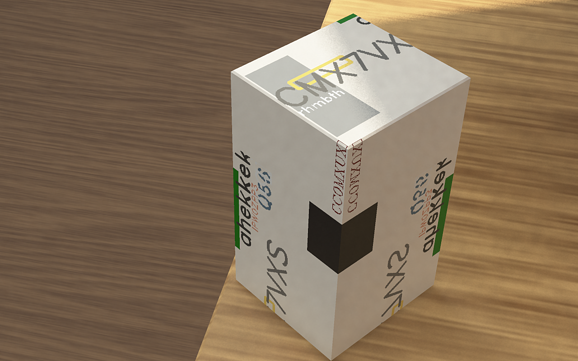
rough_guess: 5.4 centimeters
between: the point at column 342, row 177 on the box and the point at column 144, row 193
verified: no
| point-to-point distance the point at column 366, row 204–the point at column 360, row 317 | 7.1 centimeters |
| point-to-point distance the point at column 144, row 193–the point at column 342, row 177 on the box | 130.9 centimeters |
